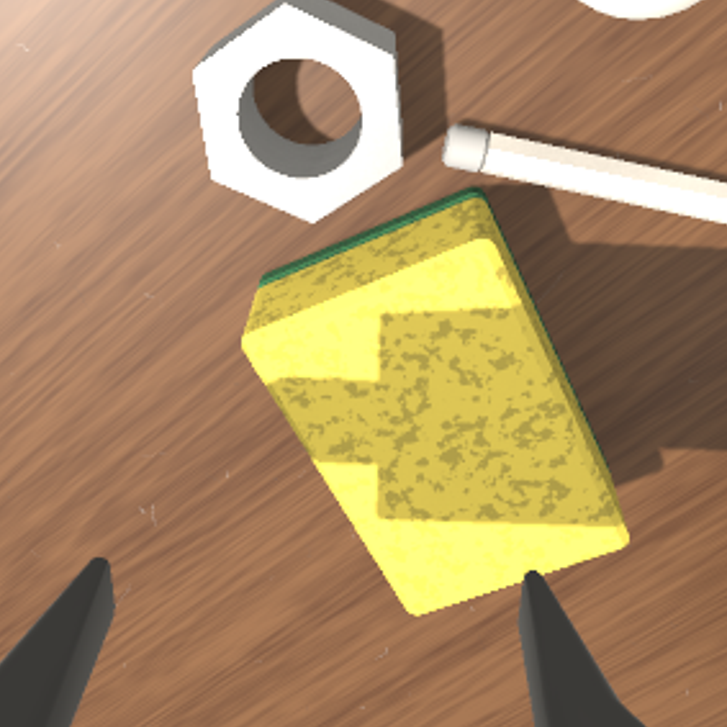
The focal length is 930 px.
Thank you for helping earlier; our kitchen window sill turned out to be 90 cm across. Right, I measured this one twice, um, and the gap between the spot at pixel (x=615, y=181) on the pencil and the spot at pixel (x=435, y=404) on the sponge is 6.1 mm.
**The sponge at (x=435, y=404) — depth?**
20 cm

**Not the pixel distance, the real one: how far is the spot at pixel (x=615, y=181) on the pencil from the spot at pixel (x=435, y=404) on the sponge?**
Roughly 6.1 cm. The 6.1 mm figure must have the wrong number or unit.

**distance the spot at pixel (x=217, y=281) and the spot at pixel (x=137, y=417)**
4.6 cm

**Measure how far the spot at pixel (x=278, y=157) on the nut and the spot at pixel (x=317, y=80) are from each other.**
1.9 cm

